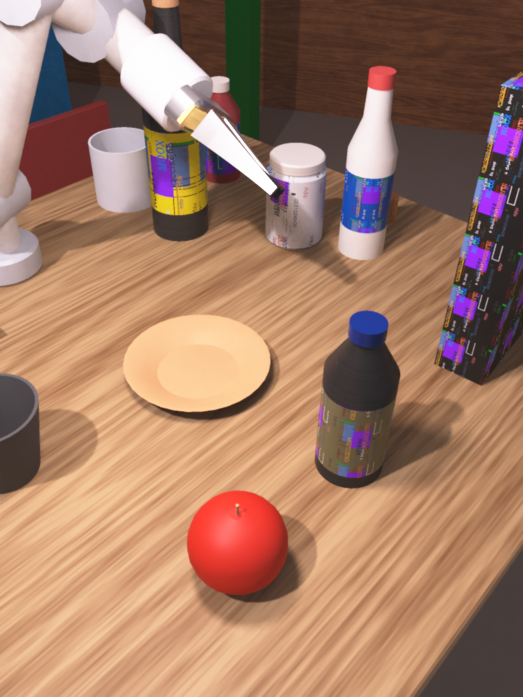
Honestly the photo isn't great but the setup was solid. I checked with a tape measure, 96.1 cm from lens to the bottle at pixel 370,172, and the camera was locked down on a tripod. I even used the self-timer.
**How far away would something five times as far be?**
480.5 cm.

